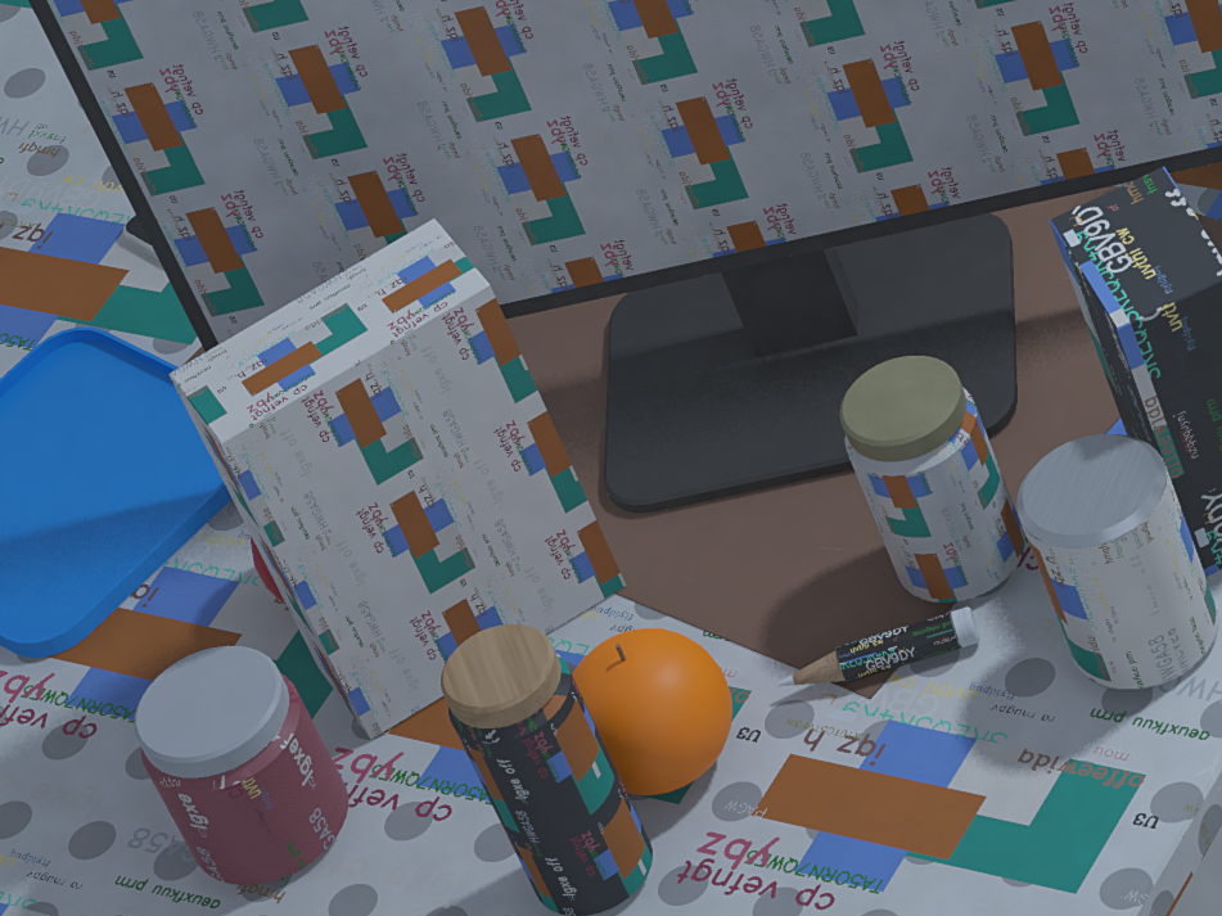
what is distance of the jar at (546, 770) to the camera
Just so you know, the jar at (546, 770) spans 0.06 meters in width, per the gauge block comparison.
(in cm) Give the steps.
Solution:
True size: about 6.0 cm (as stated)
Endpoints: (488, 797), (603, 741)
Apparent size = sqrt((603 - 488)^2 + (797 - 741)^2) = 128 px
Focal length: about 6180 px
Distance = focal length * true size / apparent size = 6180 * 6.0 / 128 = 289.7 cm
